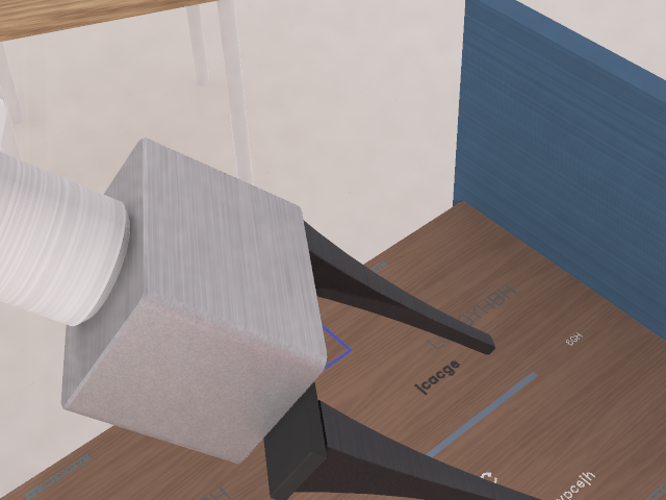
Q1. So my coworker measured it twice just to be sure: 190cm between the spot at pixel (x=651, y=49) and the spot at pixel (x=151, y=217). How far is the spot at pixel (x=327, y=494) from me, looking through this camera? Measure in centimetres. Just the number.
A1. 66

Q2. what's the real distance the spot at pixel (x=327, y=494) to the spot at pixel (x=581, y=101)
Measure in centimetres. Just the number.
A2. 28

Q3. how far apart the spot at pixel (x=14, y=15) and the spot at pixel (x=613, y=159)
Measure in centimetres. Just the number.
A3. 100

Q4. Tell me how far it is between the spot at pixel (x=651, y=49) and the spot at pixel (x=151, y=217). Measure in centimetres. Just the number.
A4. 190

